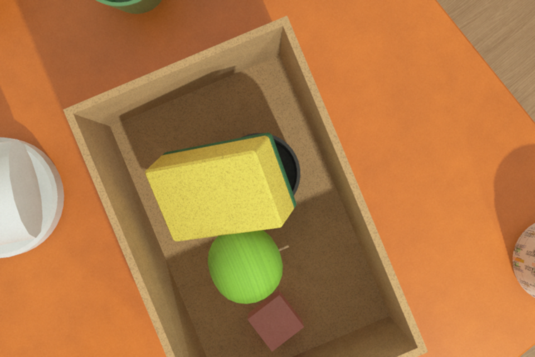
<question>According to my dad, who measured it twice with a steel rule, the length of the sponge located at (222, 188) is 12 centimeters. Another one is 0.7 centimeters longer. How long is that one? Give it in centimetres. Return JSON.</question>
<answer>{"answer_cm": 12.7}</answer>
